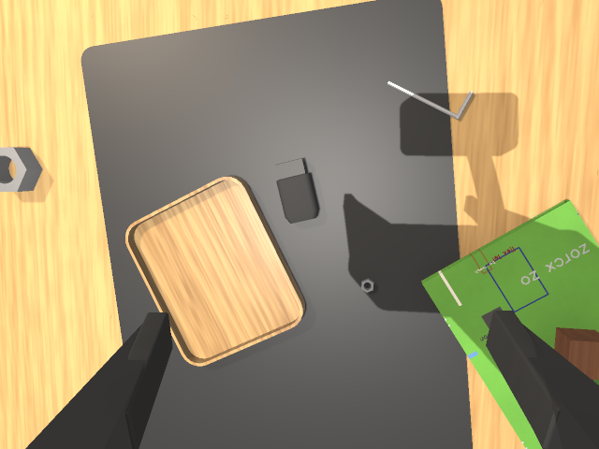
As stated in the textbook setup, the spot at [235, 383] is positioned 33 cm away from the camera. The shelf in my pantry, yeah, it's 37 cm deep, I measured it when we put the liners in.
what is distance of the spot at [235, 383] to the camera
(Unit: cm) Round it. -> 33
